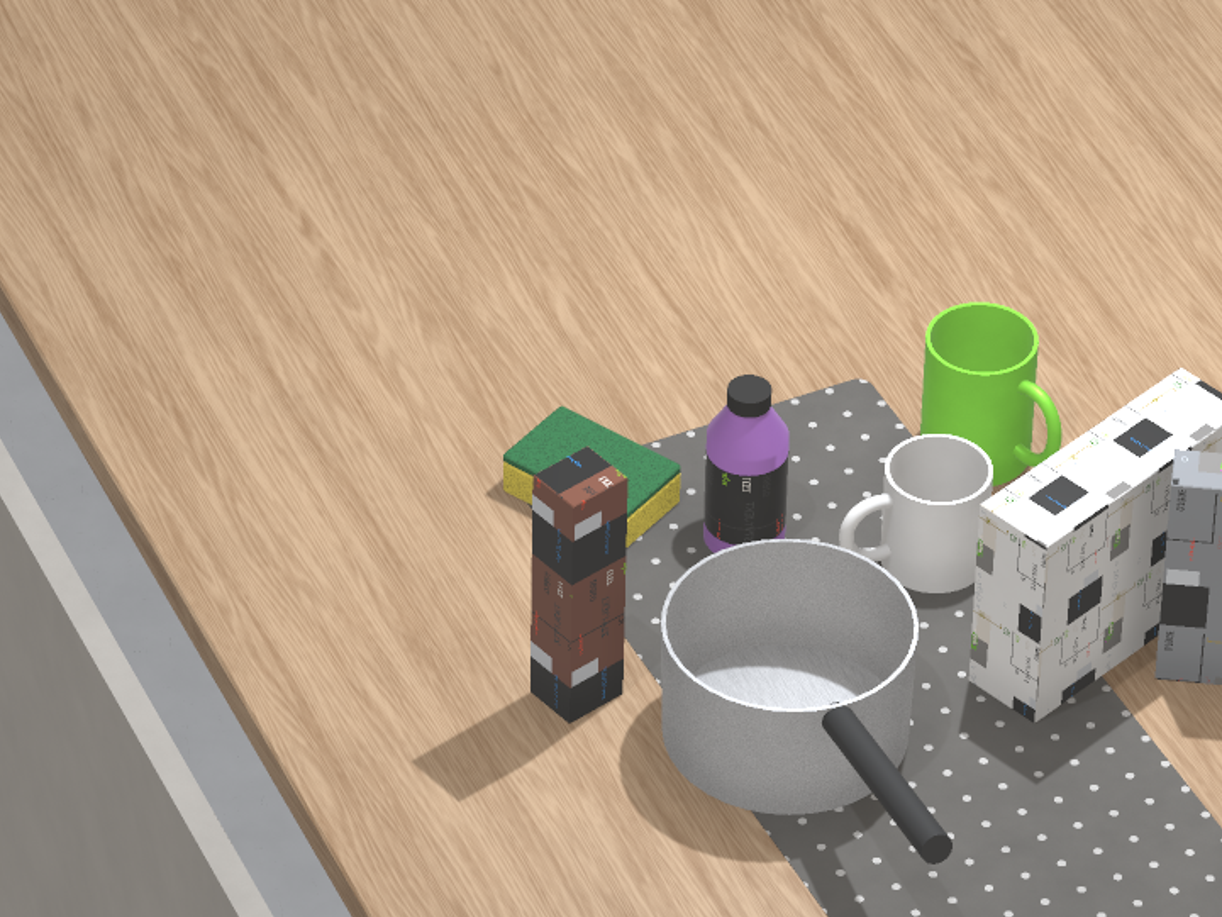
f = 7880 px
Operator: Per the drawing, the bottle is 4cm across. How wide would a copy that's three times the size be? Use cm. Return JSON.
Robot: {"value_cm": 12}
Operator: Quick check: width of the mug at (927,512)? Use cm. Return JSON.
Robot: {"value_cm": 6}
